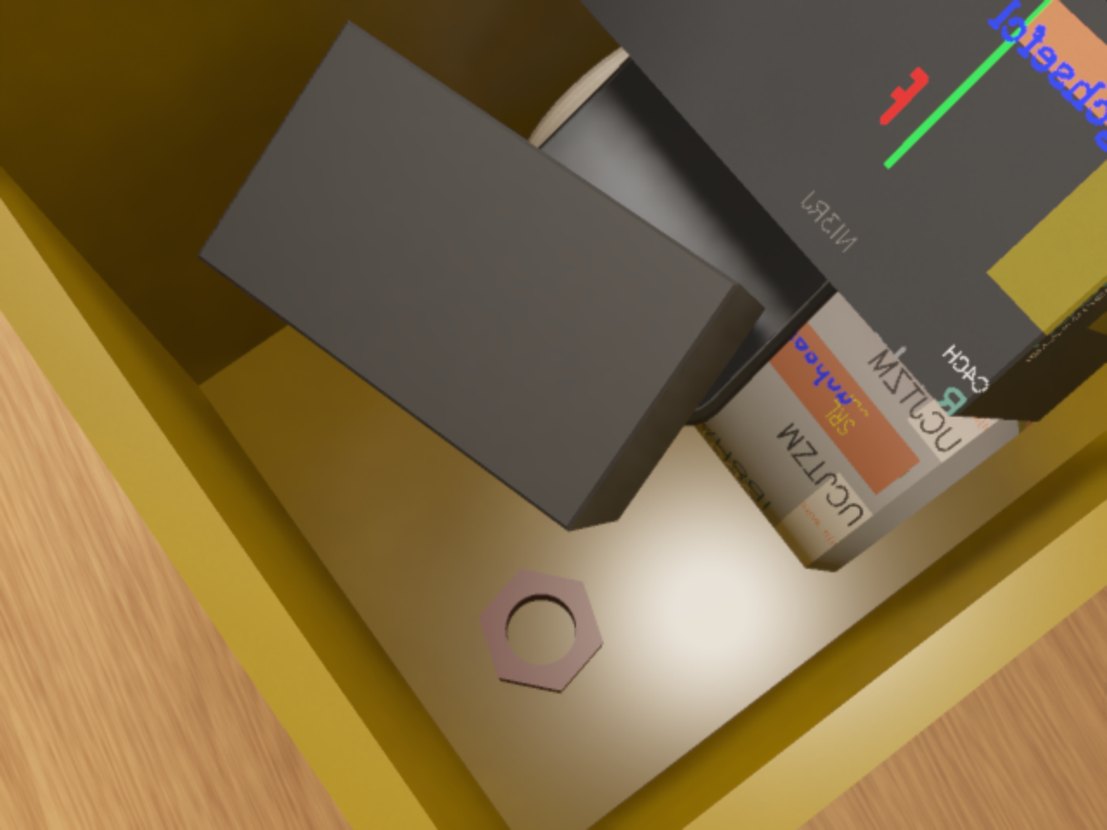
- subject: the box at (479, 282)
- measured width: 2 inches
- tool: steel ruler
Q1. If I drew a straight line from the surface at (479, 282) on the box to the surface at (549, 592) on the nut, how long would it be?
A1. 6 inches.

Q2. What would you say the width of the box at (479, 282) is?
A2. 2 inches.

